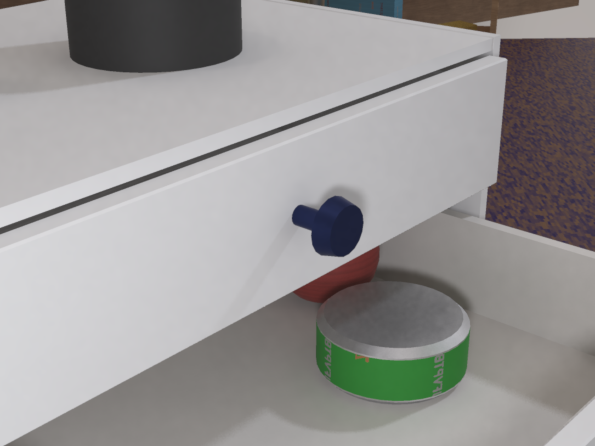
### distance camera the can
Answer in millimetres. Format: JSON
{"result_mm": 519}

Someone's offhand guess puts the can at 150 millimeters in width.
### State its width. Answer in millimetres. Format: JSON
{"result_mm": 82}

